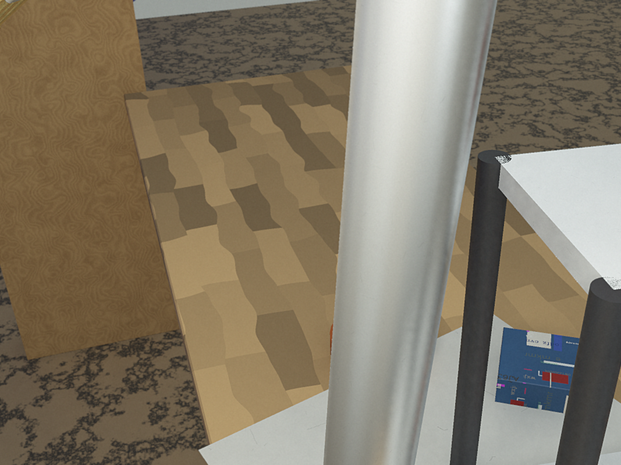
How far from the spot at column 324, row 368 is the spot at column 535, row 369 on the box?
About 21.5 cm apart.
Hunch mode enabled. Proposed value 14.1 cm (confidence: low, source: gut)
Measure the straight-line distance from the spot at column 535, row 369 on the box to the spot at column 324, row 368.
It's about 21.5 cm.
